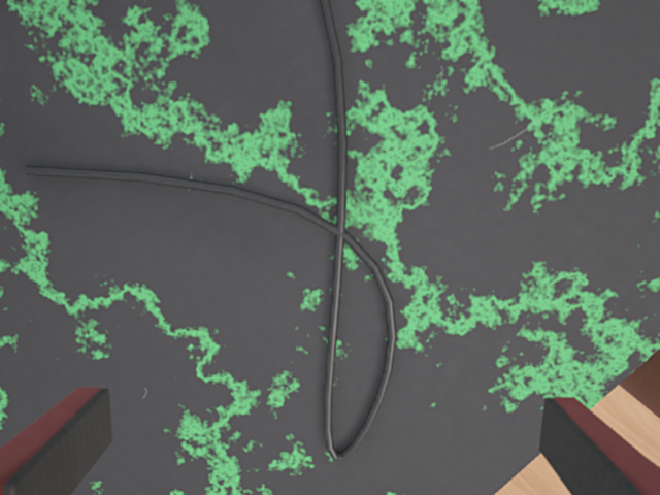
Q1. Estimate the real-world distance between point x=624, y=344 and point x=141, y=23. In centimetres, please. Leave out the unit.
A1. 24

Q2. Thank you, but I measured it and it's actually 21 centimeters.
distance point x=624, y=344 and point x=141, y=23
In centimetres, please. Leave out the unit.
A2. 21

